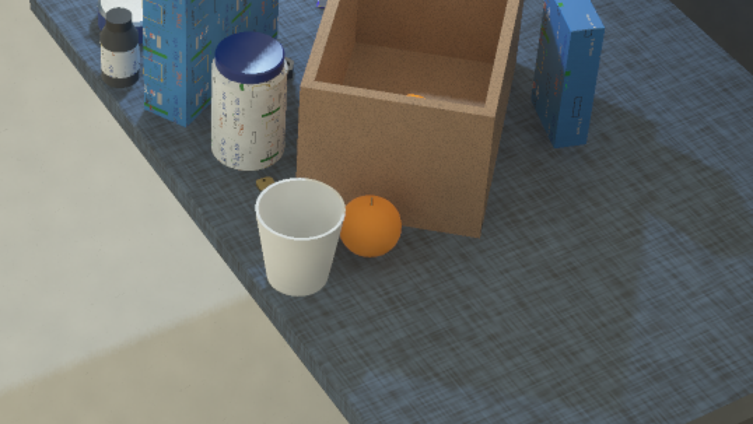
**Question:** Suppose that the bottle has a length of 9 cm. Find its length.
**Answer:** 9 cm

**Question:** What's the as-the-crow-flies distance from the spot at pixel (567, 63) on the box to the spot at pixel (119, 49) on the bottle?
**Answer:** 48 cm

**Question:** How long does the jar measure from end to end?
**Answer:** 14 cm

